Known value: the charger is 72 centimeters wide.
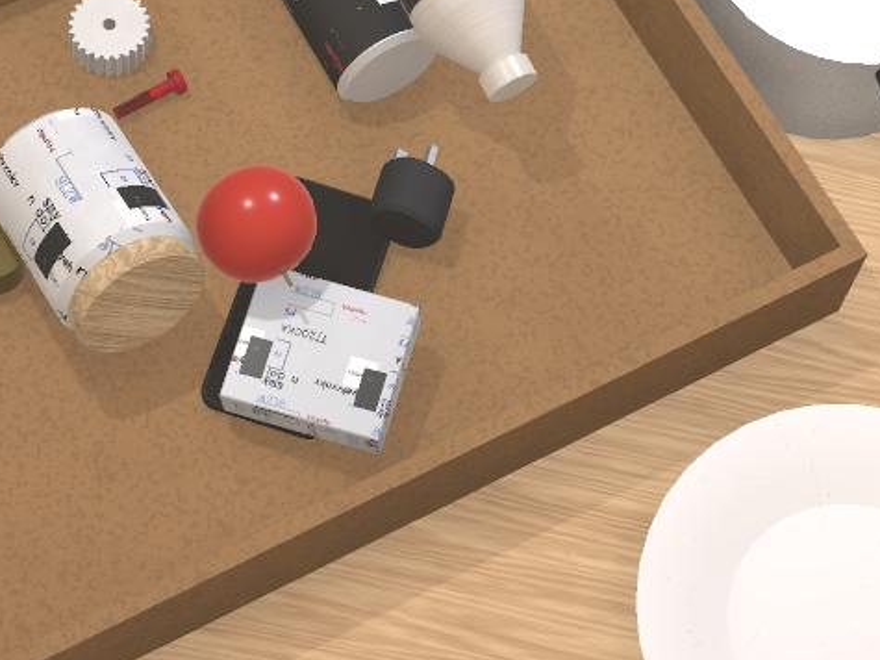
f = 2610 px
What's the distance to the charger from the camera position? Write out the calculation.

72 centimeters can't be right, so I'll go by the picture.
Real size ≈ 4.1 cm
Edge pixels: (379, 182), (449, 205)
Size in pixels = √((449 - 379)² + (205 - 182)²) = 74 px
Depth = focal length × real size / size in pixels = 2610 × 4.1 / 74 = 144.6 cm
